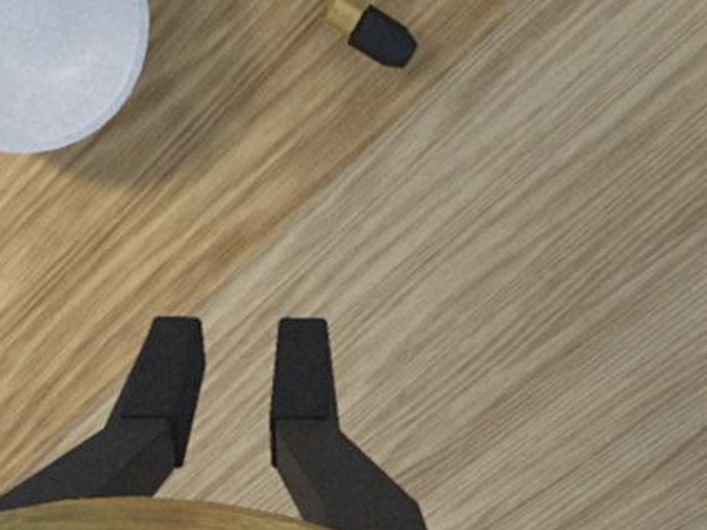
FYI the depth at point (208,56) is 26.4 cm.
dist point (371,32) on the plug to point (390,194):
7.2 cm
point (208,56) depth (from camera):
26.4 cm
